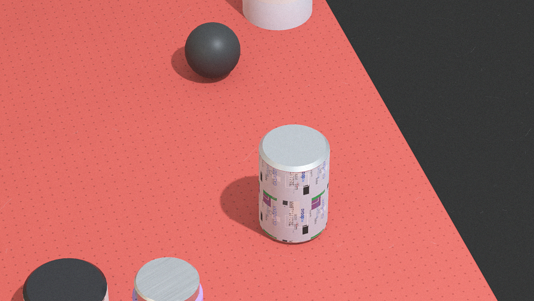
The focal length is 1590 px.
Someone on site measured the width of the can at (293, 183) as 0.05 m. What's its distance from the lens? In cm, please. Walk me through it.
Real span ≈ 5.0 cm (your figure)
Endpoints: (258, 183), (328, 183)
Apparent span = 328 - 258 = 70 px
Distance = focal length · real span / apparent span = 1590 · 5.0 / 70 = 113.6 cm
